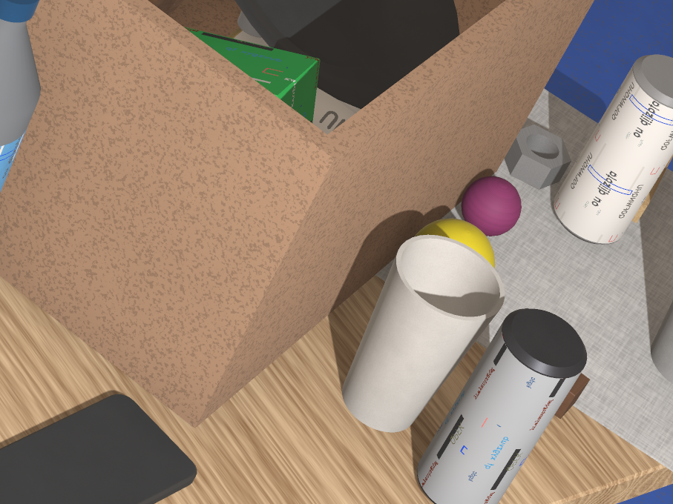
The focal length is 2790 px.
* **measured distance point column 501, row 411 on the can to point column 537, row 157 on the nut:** 0.35 m
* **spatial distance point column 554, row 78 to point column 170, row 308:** 1.66 m
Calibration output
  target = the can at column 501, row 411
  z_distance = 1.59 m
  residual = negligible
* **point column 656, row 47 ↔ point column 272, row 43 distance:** 1.73 m
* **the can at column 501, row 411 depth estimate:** 1.59 m
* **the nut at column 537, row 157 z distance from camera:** 1.9 m
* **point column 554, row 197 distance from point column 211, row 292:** 0.4 m
